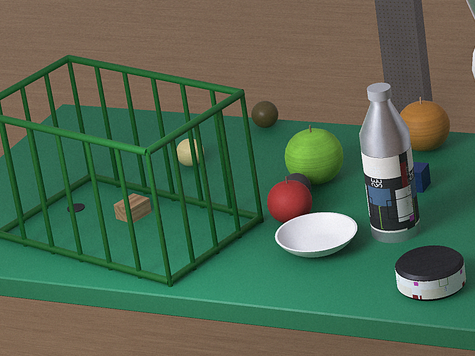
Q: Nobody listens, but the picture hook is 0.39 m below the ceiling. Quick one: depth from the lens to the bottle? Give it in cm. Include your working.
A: Physical span ≈ 6.4 cm
Opposite edges: (362, 165), (412, 159)
Span in the image = √((412 − 362)² + (165 − 159)²) = 50 px
Focal length ≈ 2080 px
Distance = focal length × physical span / span in the image = 2080 × 6.4 / 50 = 266.2 cm
